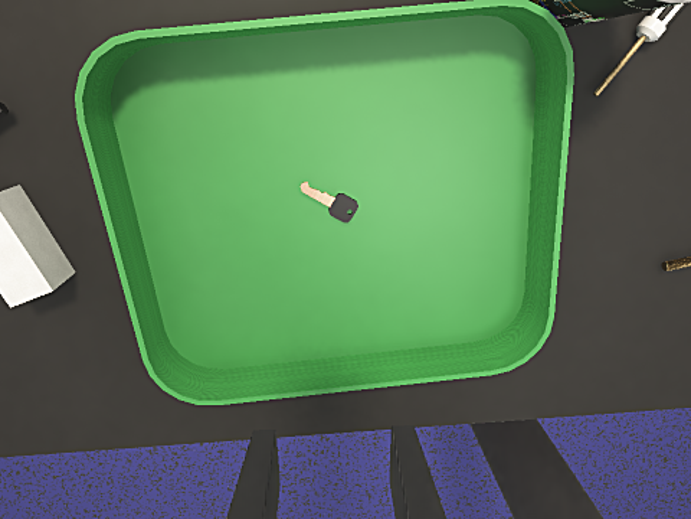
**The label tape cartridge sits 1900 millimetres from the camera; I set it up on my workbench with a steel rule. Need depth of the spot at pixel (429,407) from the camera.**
430 millimetres

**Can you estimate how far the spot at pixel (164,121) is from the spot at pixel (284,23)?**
112 millimetres

